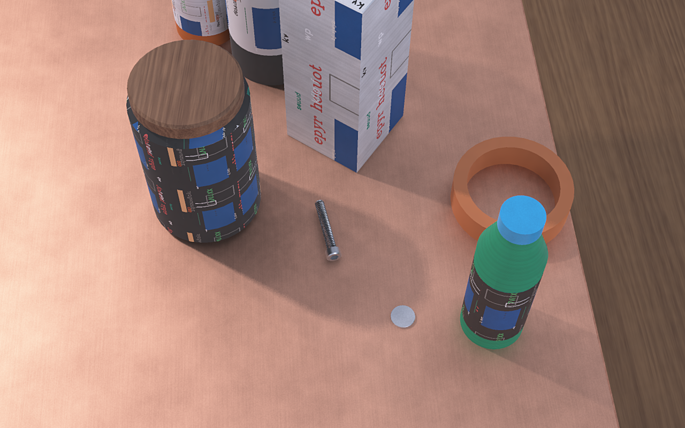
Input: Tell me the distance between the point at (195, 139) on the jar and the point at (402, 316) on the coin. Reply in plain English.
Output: From the point at (195, 139) on the jar to the point at (402, 316) on the coin it is 213mm.
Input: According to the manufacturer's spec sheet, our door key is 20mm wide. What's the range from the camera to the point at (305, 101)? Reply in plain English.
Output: Seen from the camera, the point at (305, 101) lies at a depth of 812mm.
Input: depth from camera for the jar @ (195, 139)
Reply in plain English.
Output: The depth of the jar @ (195, 139) is 695mm.
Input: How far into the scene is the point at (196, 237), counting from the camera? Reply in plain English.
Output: The z-distance from the camera to the point at (196, 237) is 796mm.
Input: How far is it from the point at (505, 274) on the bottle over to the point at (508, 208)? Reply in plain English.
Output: The straight-line distance between the point at (505, 274) on the bottle and the point at (508, 208) is 49mm.
